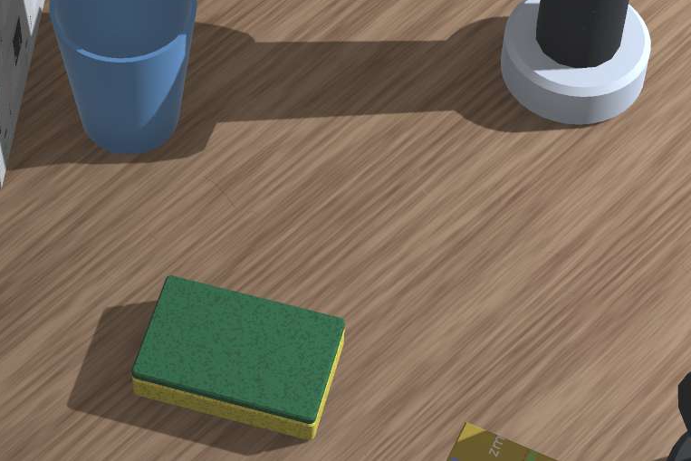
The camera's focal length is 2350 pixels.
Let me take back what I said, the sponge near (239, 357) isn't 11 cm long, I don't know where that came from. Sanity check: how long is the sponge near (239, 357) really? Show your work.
Depth ~ 128.8 cm
Edge pixels: (146, 332), (332, 381)
Size in pixels = sqrt((332 - 146)**2 + (381 - 332)**2) = 192 px
True size = depth * size in pixels / focal length = 128.8 * 192 / 2350 = 10.5 cm
